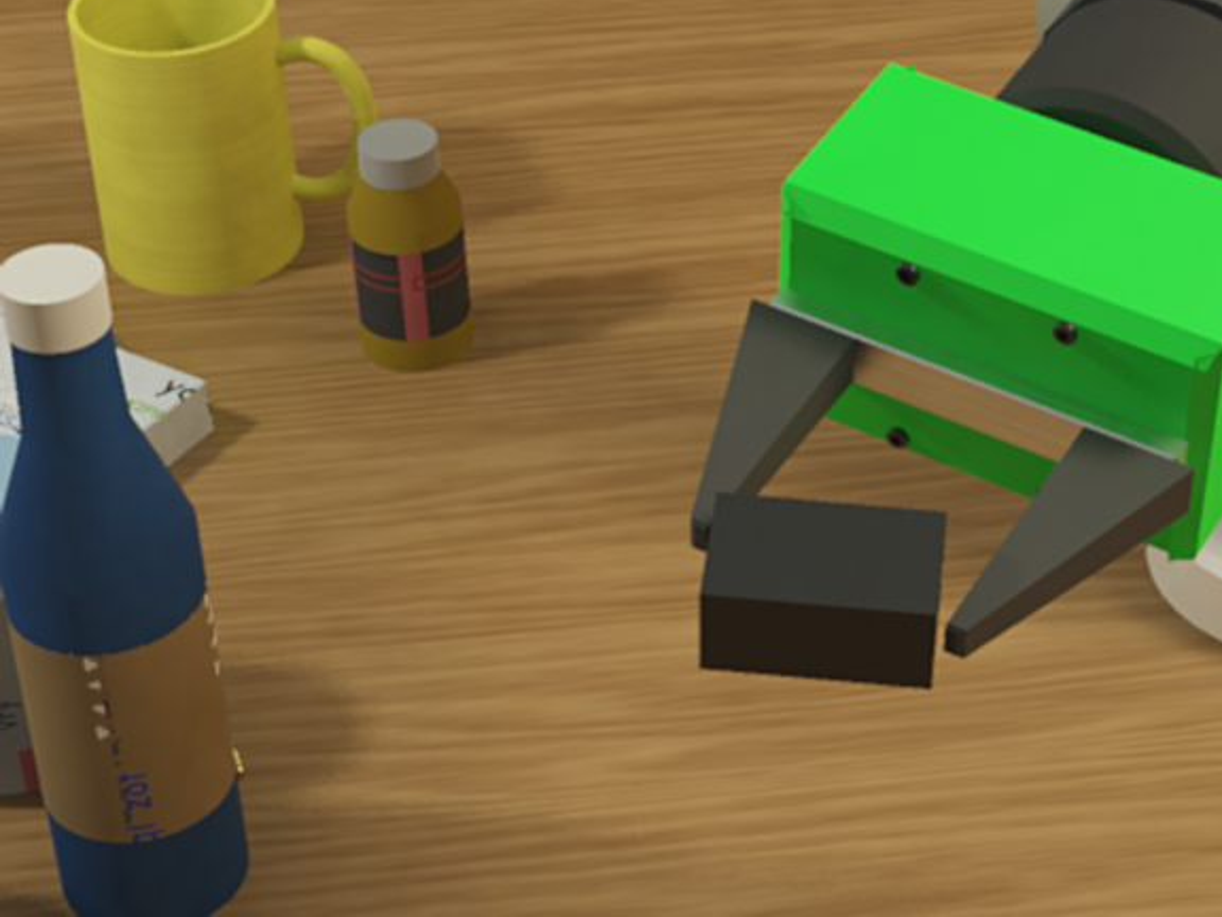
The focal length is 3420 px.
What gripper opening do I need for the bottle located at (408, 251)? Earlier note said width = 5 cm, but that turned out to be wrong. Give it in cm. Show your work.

Depth ≈ 130.4 cm
Endpoints: (351, 252), (462, 239)
Span in the image = √((462 - 351)² + (252 - 239)²) = 112 px
Real span = depth · span in the image / focal length = 130.4 · 112 / 3420 = 4.3 cm
